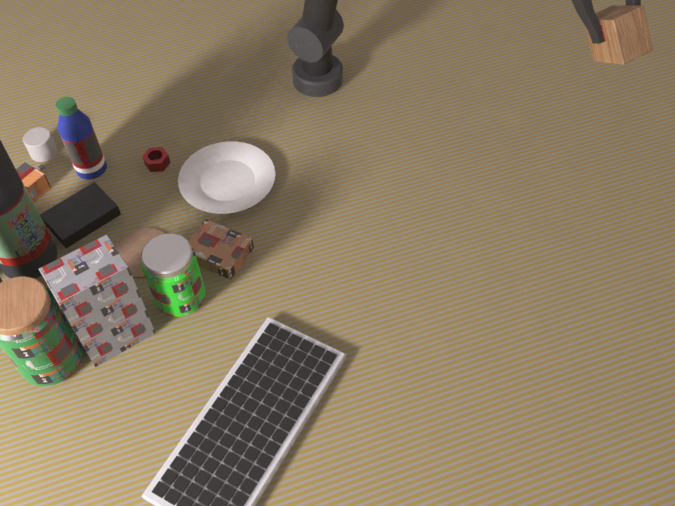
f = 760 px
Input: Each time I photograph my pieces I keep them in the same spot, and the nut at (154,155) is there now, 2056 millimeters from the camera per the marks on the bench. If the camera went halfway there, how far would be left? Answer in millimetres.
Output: 1028
